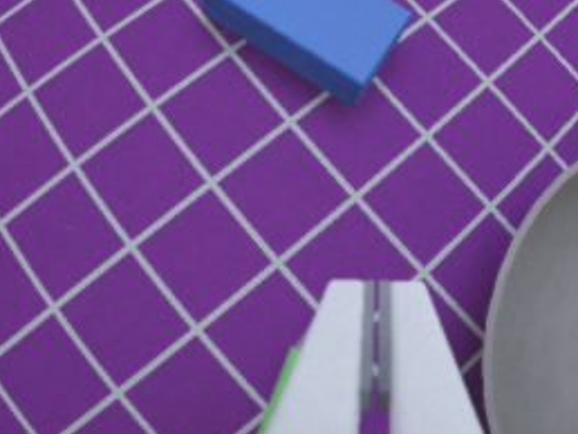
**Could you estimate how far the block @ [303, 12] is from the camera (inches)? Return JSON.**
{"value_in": 8}

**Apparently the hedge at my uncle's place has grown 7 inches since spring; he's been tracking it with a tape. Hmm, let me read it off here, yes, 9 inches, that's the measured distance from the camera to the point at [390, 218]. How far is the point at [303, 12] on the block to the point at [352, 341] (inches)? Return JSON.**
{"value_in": 6}

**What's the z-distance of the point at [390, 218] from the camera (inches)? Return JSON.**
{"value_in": 9}

